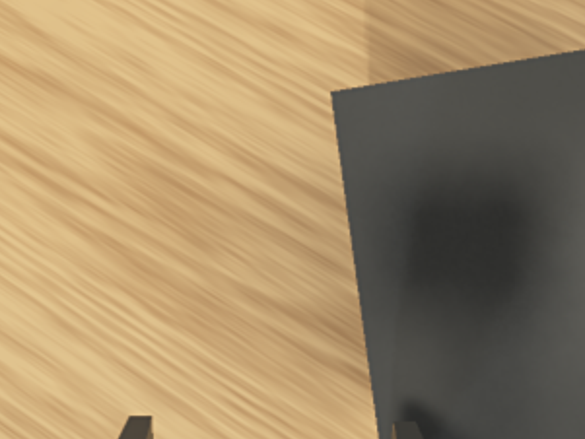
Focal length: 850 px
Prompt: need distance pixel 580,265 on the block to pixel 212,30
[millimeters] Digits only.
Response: 103

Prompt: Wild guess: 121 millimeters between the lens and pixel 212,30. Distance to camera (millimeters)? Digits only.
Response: 187

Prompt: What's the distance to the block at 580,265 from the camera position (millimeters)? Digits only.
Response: 116

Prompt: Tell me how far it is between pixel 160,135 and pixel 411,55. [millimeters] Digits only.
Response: 58

